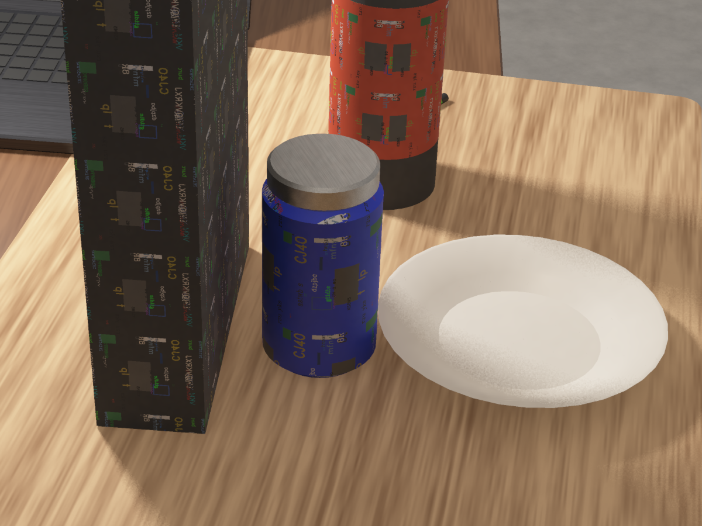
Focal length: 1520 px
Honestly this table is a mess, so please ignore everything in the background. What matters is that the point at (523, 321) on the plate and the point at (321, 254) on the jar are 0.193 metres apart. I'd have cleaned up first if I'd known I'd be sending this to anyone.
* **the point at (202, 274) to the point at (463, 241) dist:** 0.278 metres
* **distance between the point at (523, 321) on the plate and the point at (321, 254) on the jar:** 0.193 metres
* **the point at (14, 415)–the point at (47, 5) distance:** 0.589 metres
